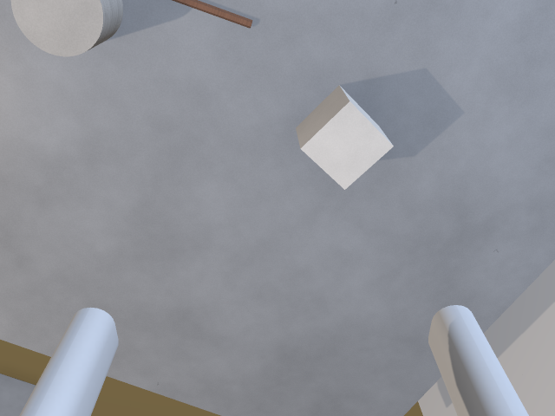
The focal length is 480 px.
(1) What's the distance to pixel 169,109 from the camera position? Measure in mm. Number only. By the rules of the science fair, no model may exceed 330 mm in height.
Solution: 306
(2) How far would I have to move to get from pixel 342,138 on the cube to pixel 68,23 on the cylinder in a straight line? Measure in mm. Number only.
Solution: 157
